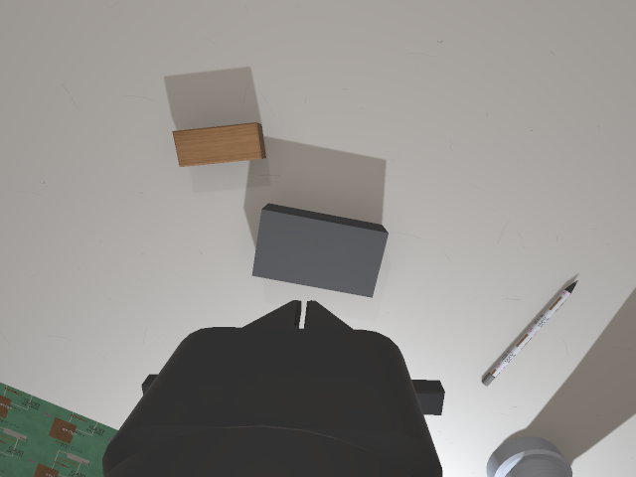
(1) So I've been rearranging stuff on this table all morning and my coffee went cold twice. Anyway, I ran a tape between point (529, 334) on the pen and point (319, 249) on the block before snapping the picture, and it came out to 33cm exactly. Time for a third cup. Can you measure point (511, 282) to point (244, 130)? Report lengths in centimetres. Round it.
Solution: 41
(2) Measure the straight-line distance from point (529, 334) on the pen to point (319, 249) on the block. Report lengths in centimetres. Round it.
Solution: 33
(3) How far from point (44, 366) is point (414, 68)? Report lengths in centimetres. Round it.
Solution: 68
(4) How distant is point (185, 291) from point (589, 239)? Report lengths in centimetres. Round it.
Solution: 56
